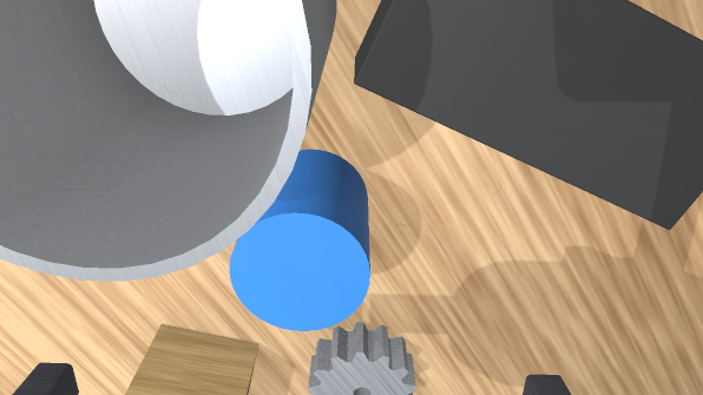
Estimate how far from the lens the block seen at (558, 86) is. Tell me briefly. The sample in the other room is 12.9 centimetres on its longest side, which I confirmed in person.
It's 14.9 centimetres away.
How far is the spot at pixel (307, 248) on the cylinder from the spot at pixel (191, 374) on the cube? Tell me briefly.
About 9.5 centimetres.
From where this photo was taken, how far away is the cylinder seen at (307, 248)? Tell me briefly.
That's 15.8 centimetres.
